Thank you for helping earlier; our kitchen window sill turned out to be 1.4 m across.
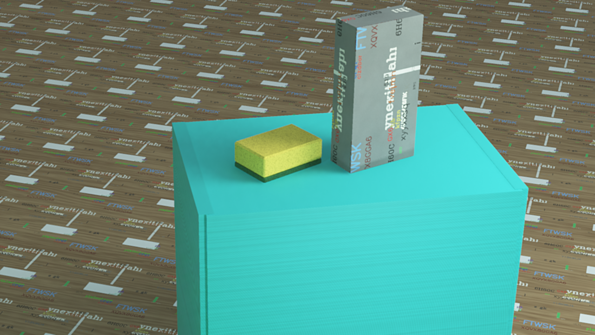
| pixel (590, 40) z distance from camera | 3.2 m |
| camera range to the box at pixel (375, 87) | 1.3 m |
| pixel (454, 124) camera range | 1.5 m |
